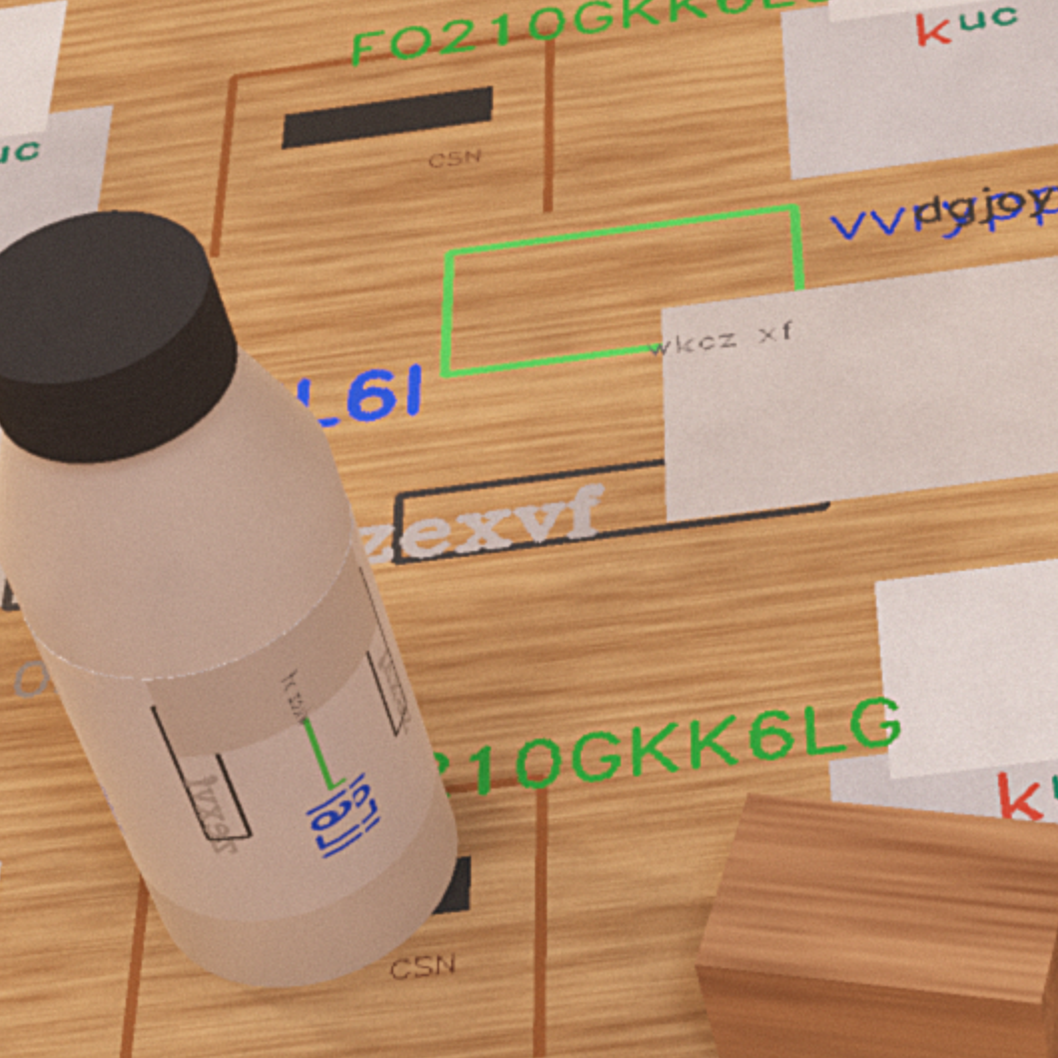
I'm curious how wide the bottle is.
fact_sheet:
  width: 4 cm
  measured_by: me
4 cm
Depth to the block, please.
approximately 40 cm
